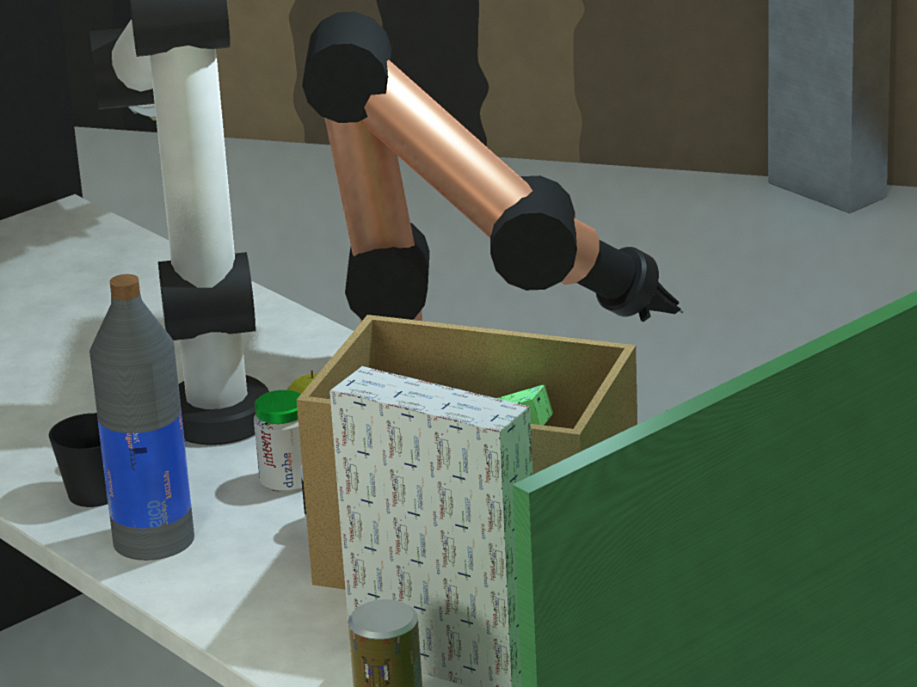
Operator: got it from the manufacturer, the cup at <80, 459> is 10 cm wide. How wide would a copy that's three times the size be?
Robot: It works out to 30 cm.
